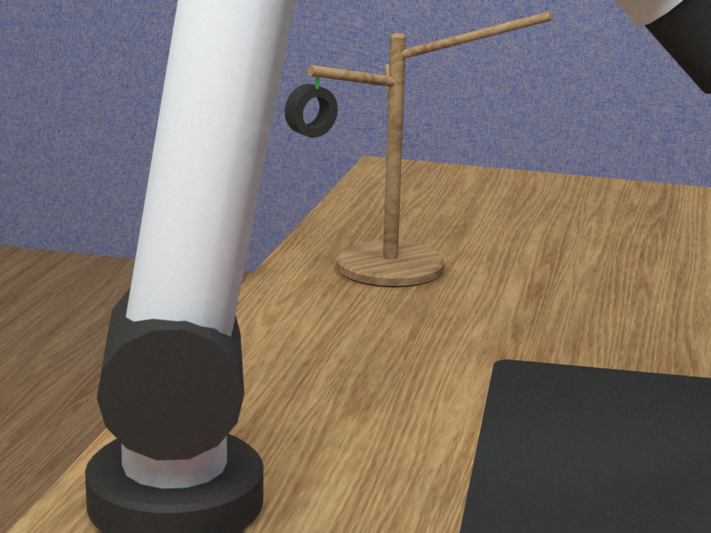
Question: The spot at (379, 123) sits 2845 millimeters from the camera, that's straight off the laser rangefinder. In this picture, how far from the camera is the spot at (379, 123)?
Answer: 2845 millimeters

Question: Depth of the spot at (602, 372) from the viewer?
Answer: 915 millimeters

